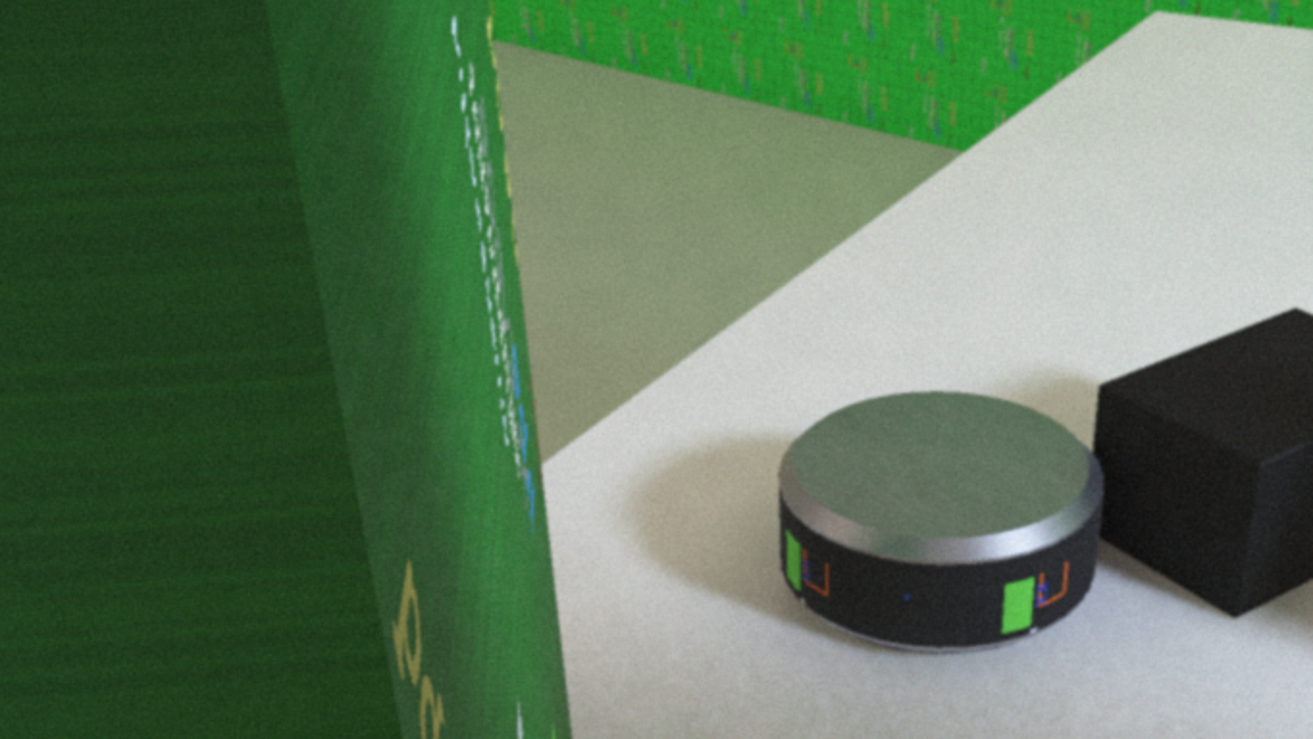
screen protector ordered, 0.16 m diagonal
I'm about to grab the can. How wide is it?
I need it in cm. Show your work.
Depth ≈ 42.0 cm
Edge pixels: (780, 522), (1100, 522)
Size in the image = 1100 - 780 = 320 px
Focal length ≈ 1660 px
True size = depth · size in the image / focal length = 42.0 · 320 / 1660 = 8.1 cm
